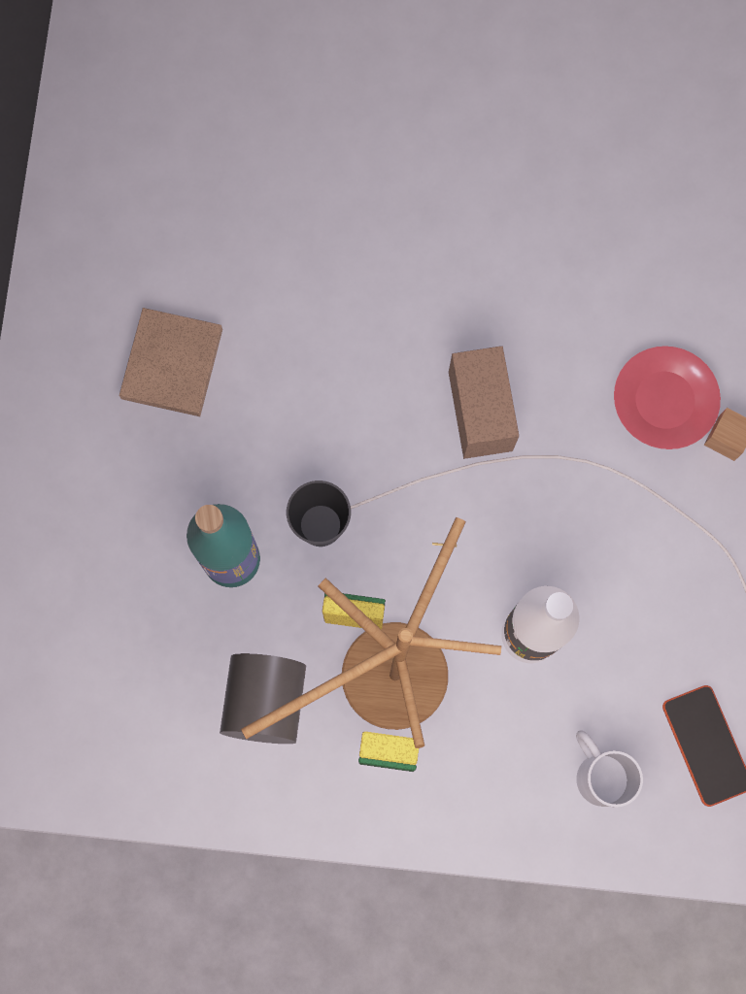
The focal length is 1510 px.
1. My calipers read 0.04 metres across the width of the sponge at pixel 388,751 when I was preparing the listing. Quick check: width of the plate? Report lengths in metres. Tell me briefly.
0.16 metres
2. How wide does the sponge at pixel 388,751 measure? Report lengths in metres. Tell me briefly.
0.04 metres wide.
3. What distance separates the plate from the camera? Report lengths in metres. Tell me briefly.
2.27 metres.
